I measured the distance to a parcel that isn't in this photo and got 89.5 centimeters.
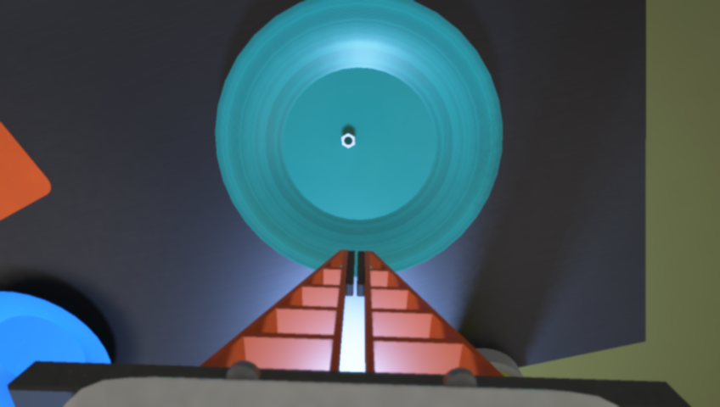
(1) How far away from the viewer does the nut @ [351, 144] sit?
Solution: I'd say 26.1 centimeters.
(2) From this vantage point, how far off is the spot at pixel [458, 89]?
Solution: I'd say 24.3 centimeters.
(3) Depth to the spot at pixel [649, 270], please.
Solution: I'd estimate 121.5 centimeters.
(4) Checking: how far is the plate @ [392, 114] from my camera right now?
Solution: Close to 25.9 centimeters.
